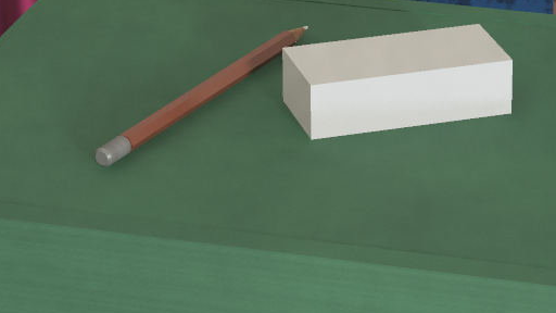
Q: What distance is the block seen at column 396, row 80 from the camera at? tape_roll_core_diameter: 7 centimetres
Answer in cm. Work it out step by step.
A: True span: about 8.6 cm
Endpoints: (284, 95), (511, 66)
Apparent span = sqrt((511 - 284)^2 + (95 - 66)^2) = 229 px
Focal length: about 2850 px
Depth = focal length * true span / apparent span = 2850 * 8.6 / 229 = 107.0 cm
